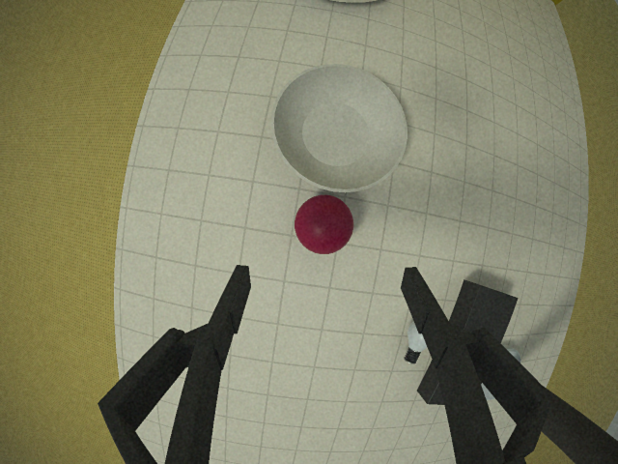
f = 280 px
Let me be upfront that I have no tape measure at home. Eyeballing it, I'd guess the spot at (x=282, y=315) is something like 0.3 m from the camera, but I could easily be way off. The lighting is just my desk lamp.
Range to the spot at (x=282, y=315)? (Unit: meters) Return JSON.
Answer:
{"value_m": 0.293}
